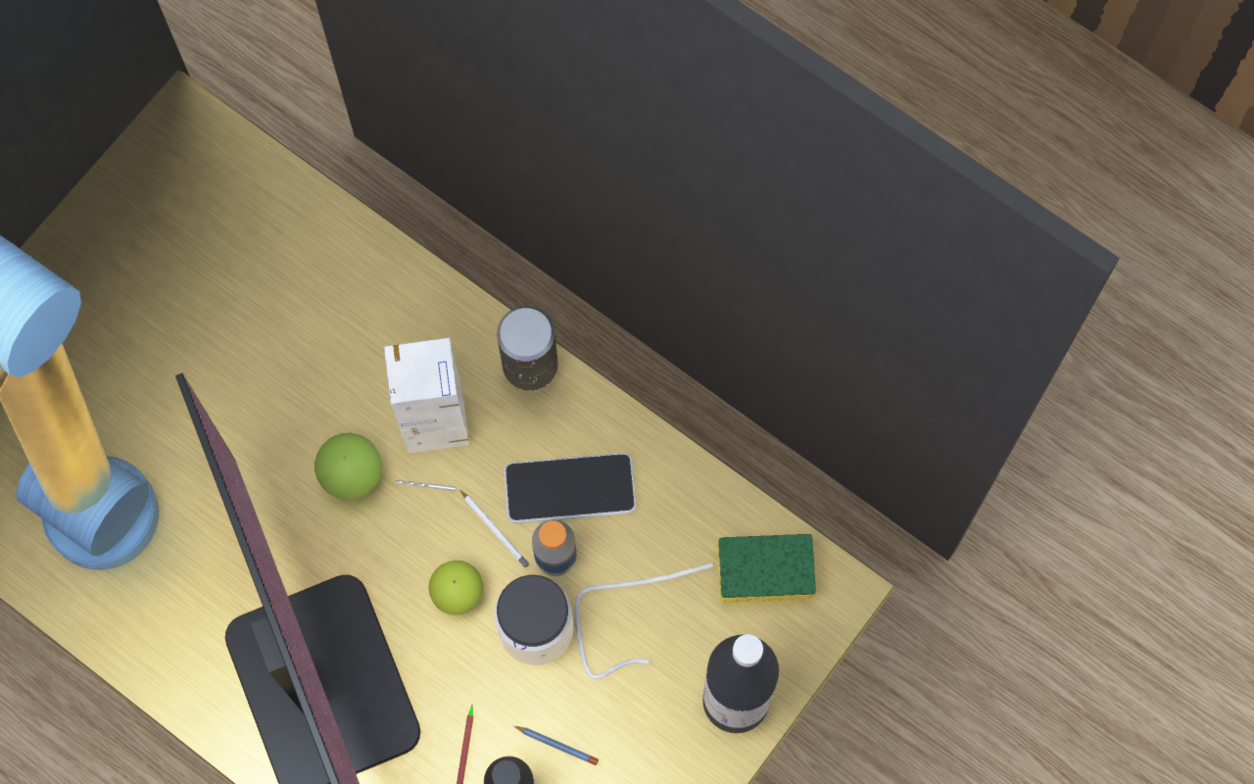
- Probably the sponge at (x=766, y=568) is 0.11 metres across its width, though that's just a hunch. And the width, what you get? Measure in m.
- 0.07 meters.
